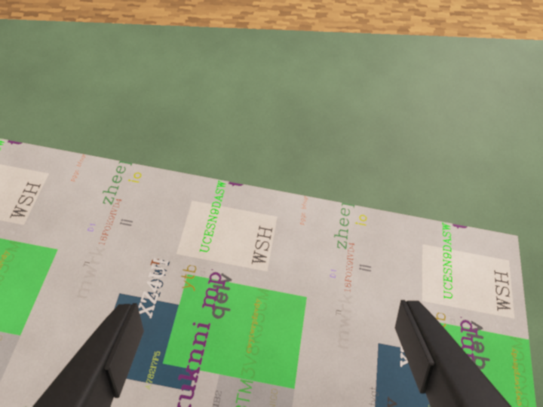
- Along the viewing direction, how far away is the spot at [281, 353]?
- 17.3 centimetres
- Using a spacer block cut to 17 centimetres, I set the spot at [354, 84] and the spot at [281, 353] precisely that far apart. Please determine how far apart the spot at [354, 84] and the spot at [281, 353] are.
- 17 centimetres
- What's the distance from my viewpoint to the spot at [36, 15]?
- 115.7 centimetres
